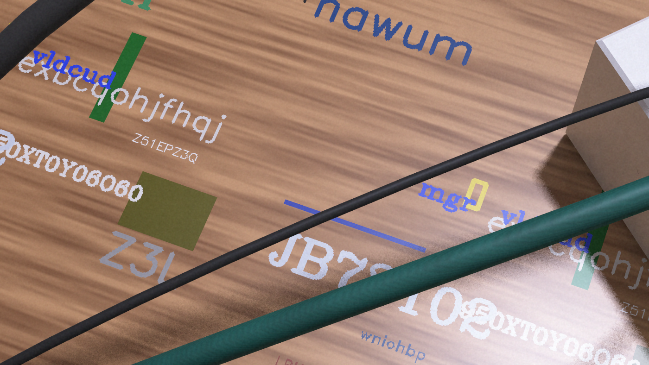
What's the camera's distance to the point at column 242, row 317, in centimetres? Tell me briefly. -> Somewhere near 72.2 centimeters.
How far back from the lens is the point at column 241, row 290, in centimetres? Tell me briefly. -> Estimated at 72.8 centimeters.
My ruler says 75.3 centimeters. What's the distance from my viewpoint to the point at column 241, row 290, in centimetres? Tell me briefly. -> According to the information above, 75.3 centimeters.
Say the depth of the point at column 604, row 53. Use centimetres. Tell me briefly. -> 69.8 centimeters.
